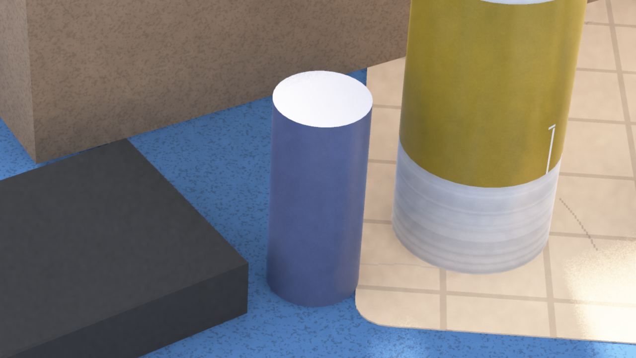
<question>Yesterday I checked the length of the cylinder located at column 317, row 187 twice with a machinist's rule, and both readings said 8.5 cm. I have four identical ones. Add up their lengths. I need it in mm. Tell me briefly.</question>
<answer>That comes to 340 mm.</answer>
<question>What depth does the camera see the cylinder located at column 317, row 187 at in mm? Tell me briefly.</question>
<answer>The distance between the lens and the cylinder located at column 317, row 187 is 581 mm.</answer>
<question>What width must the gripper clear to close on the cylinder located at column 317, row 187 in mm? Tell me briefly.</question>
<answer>The physical width of the cylinder located at column 317, row 187 comes out to 33 mm.</answer>
